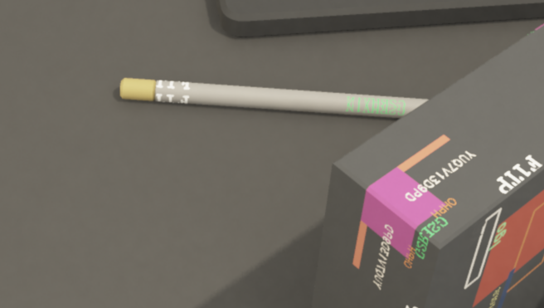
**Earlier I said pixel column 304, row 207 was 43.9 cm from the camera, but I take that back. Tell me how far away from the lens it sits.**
38.2 cm

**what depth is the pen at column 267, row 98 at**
40.9 cm

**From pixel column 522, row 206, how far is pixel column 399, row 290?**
3.8 cm

